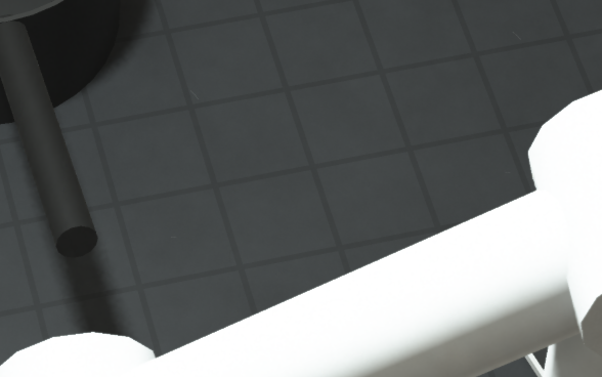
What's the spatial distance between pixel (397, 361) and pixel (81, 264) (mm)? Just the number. 721
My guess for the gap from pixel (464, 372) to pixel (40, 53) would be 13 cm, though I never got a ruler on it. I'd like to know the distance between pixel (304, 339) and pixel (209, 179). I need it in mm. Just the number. 739
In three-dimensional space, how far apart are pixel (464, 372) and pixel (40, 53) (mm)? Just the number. 751
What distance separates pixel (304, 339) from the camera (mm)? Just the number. 879
